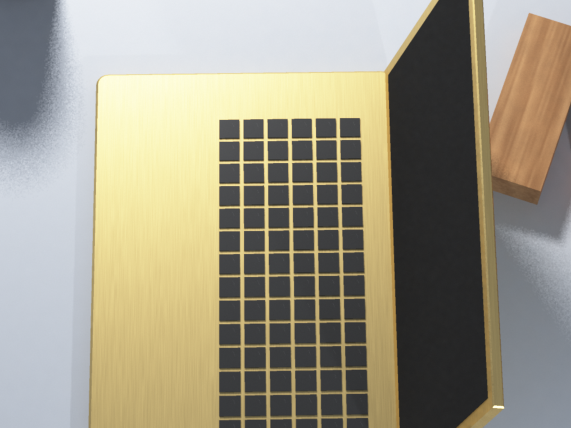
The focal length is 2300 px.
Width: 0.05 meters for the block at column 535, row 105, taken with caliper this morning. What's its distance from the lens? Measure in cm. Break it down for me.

Real size = 5.0 cm (as stated)
Edges: (499, 96), (565, 119)
Apparent size = √((565 - 499)² + (119 - 96)²) = 70 px
Depth = focal length · real size / apparent size = 2300 · 5.0 / 70 = 164.3 cm
